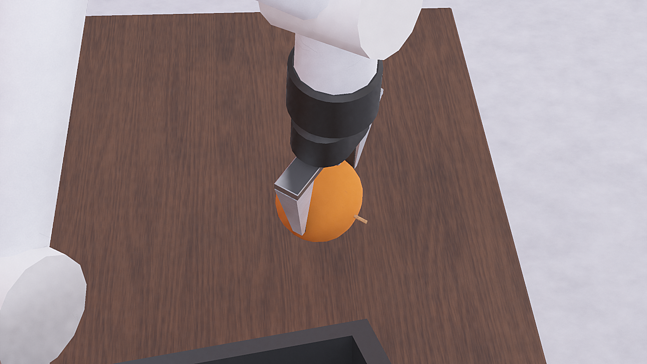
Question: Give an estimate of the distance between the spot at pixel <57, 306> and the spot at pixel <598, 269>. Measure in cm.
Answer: 177.8 cm

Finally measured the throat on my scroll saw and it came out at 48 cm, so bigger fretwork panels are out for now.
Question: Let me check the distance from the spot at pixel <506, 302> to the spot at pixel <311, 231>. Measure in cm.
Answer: 17.5 cm

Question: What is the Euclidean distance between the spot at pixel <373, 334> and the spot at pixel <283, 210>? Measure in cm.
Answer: 33.6 cm

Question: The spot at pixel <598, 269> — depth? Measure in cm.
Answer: 263.7 cm

